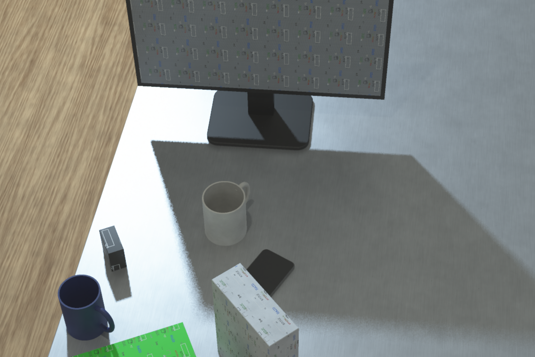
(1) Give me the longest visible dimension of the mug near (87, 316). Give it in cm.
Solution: approximately 12 centimetres
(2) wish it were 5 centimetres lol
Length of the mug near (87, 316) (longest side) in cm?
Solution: approximately 12 centimetres
